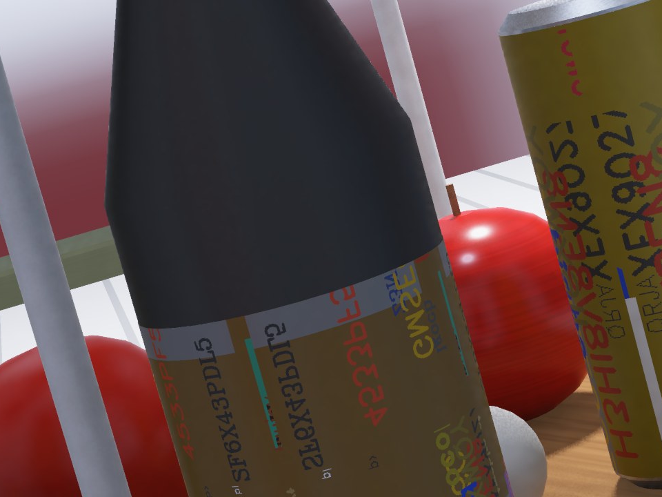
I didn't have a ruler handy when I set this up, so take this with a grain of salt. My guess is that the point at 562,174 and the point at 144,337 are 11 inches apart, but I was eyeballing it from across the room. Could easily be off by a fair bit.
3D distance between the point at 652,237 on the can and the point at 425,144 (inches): 11.5
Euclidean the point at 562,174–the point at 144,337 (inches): 8
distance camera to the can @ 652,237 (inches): 23.3
